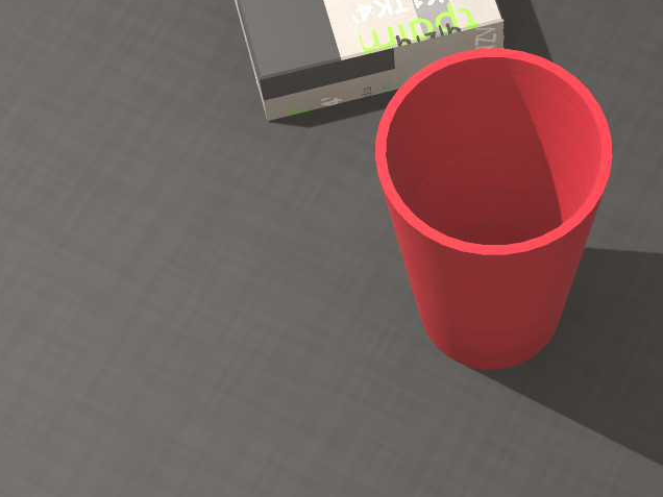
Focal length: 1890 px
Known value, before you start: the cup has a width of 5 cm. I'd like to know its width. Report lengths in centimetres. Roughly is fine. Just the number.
5
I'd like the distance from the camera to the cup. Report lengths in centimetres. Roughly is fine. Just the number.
48
